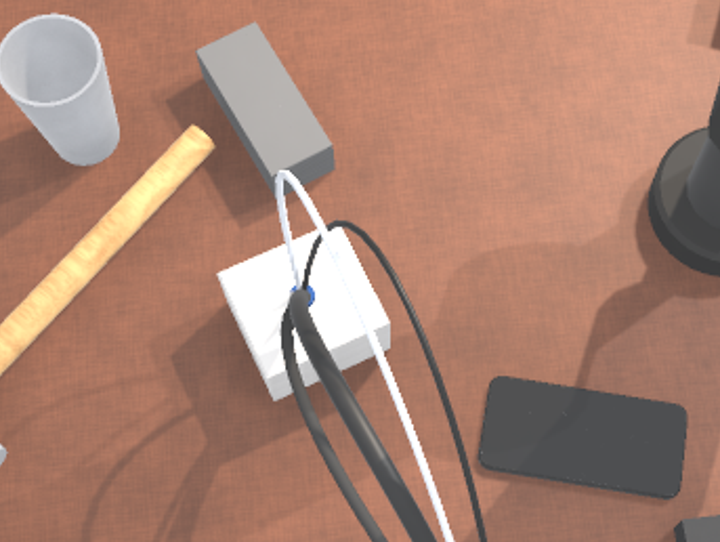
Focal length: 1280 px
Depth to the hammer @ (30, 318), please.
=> Around 939 millimetres.
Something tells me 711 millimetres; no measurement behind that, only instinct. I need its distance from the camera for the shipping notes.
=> Around 939 millimetres.
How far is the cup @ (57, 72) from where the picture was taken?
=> Around 982 millimetres.
